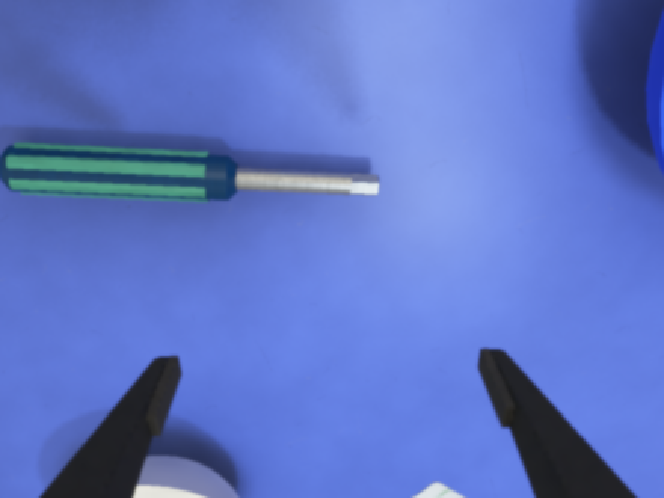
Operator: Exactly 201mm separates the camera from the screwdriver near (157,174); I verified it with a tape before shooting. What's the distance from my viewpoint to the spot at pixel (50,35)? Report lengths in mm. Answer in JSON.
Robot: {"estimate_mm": 192}
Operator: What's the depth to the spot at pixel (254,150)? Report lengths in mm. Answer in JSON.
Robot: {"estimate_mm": 218}
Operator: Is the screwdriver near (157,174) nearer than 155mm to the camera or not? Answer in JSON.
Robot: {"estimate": false}
